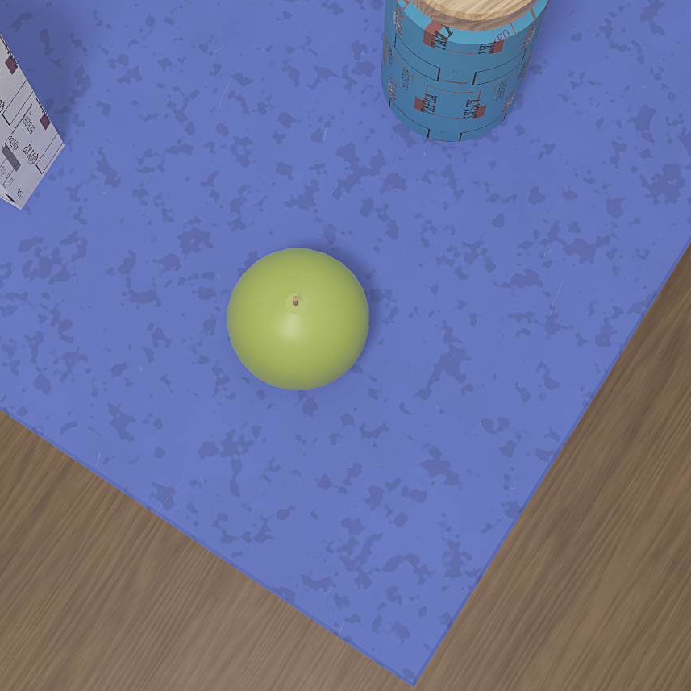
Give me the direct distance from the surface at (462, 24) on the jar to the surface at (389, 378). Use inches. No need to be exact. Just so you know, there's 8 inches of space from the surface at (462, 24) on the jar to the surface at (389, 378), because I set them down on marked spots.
8 inches
